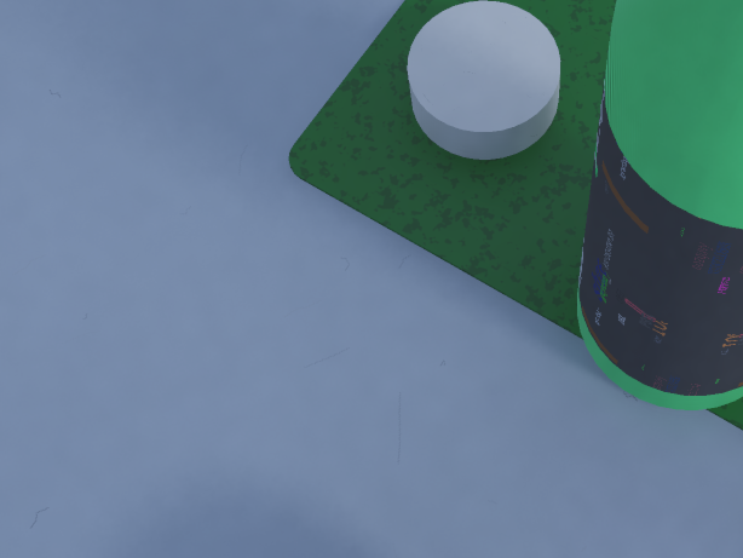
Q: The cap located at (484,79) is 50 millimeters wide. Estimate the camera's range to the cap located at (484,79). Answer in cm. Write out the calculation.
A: Real size = 5.0 cm (as stated)
Edge pixels: (409, 80), (559, 80)
Size in pixels = 559 − 409 = 150 px
Focal length ≈ 1300 px
Distance from the camera = focal length × real size ÷ size in pixels = 1300 × 5.0 ÷ 150 = 43.3 cm
